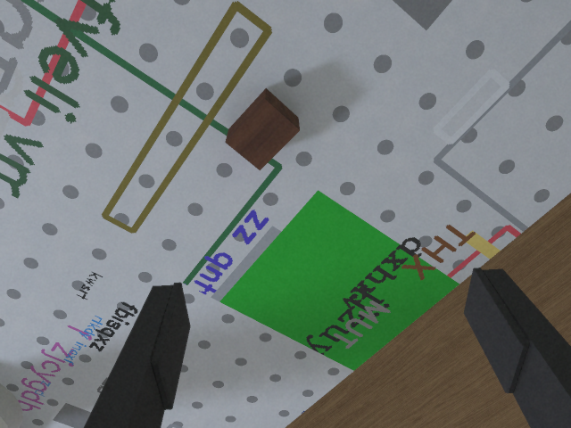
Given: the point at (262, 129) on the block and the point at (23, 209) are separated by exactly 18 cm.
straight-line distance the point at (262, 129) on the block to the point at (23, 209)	18 cm
